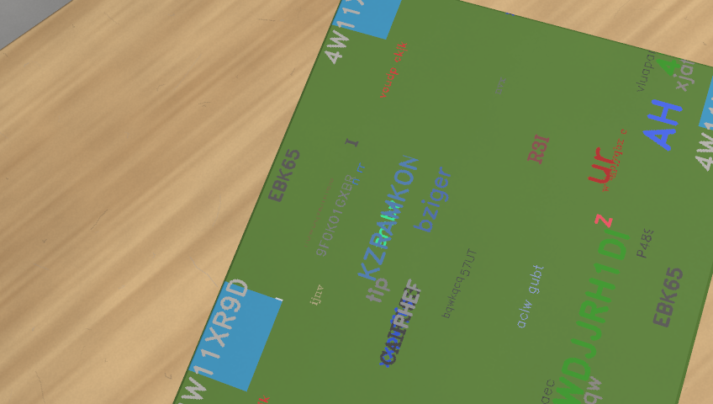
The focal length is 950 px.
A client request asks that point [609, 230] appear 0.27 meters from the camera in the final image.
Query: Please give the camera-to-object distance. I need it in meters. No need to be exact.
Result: 0.23
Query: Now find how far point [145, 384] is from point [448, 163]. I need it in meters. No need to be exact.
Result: 0.15
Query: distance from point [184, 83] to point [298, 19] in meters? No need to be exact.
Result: 0.05
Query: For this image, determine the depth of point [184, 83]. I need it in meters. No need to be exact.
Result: 0.36
